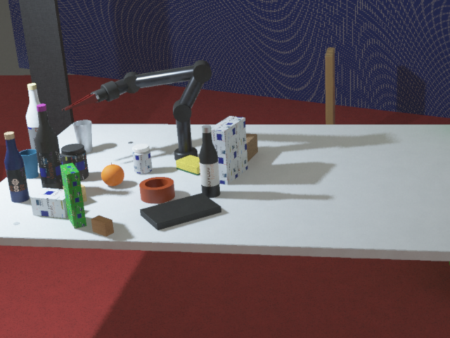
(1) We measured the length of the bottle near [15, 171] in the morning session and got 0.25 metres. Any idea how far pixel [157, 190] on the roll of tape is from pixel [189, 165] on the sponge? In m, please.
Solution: 0.28
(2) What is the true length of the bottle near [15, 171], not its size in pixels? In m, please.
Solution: 0.25
